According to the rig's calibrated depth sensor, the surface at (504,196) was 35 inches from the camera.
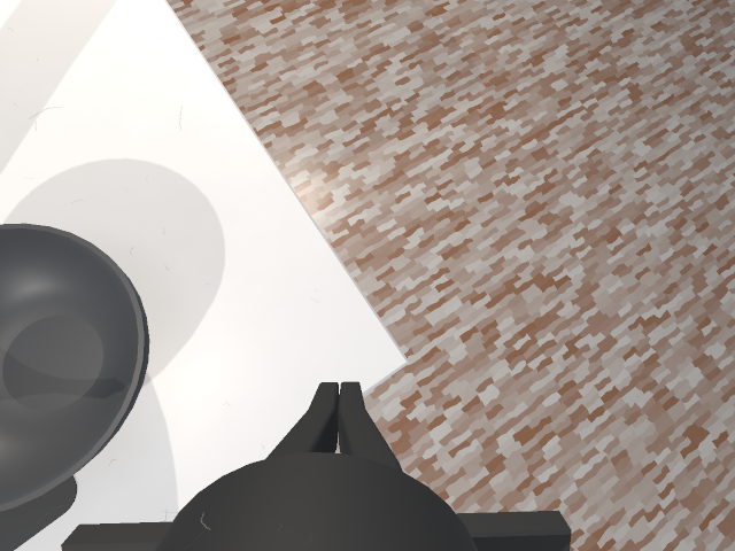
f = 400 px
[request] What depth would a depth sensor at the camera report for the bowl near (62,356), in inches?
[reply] 8.5
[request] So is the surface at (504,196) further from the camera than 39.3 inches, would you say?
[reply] No.
